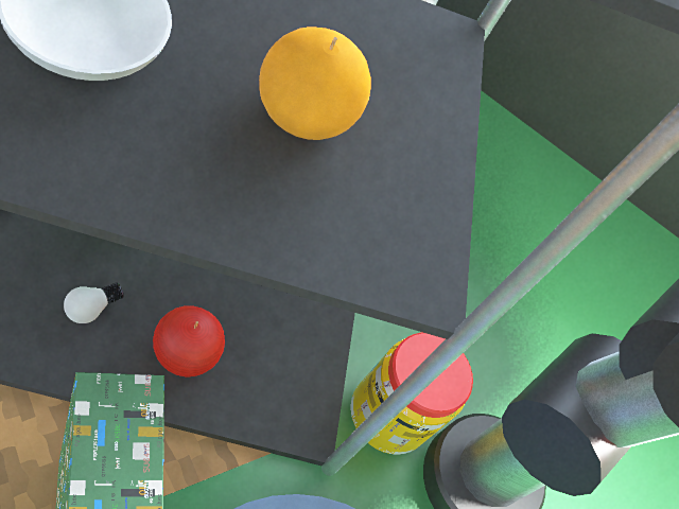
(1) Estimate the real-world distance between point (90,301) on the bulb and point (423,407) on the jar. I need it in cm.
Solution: 31.7 centimetres
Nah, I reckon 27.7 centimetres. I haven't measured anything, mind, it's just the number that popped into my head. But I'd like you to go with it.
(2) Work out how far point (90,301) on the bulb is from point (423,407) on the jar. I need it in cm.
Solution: 31.7 centimetres
